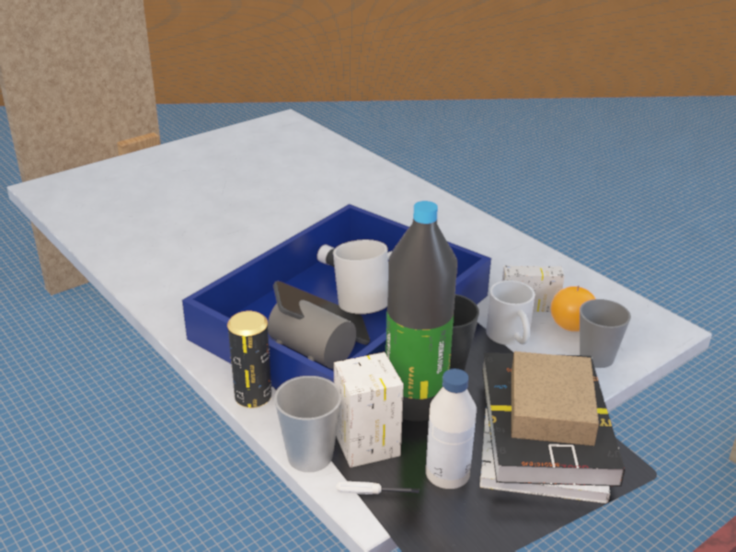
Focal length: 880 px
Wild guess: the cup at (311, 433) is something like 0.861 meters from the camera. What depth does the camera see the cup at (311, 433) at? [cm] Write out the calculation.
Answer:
Real size ≈ 12.1 cm
Edges: (307, 376), (307, 472)
Size in pixels = 472 - 376 = 96 px
Distance = focal length · real size / size in pixels = 880 · 12.1 / 96 = 110.9 cm
